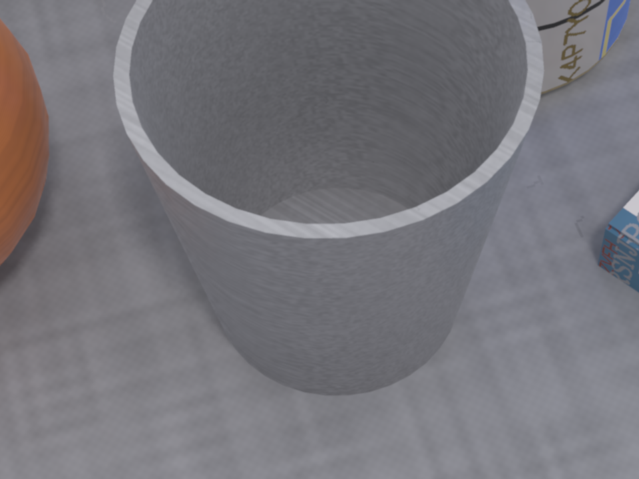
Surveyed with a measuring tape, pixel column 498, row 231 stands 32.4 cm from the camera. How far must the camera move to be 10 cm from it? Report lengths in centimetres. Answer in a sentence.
It works out to 22.4 cm.

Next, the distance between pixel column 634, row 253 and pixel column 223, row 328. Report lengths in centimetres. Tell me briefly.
Straight line: 8.1 cm.

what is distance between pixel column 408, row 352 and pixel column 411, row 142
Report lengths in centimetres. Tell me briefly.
4.3 cm

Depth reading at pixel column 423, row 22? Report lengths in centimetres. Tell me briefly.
28.7 cm.

